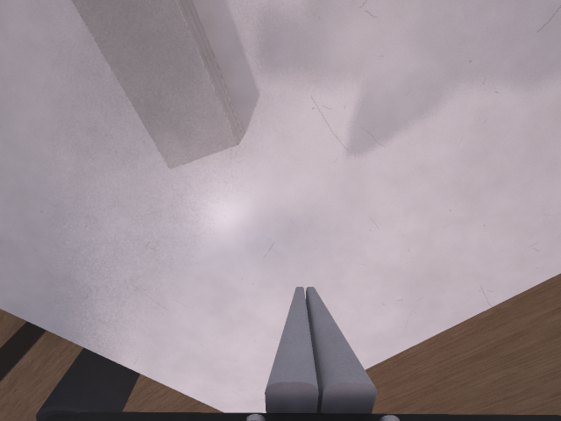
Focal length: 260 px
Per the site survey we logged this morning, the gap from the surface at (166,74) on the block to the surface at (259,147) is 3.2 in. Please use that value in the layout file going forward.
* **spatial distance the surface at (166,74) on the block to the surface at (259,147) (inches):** 3.2
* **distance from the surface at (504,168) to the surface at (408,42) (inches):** 5.2
